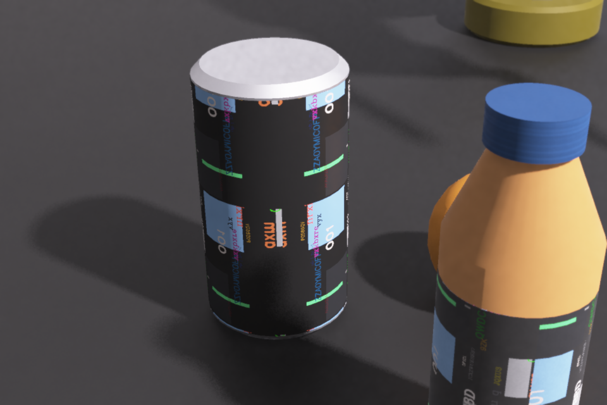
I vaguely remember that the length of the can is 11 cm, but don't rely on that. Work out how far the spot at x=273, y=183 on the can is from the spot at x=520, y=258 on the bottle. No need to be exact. 13 cm
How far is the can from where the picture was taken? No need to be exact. 35 cm
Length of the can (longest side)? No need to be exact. 13 cm
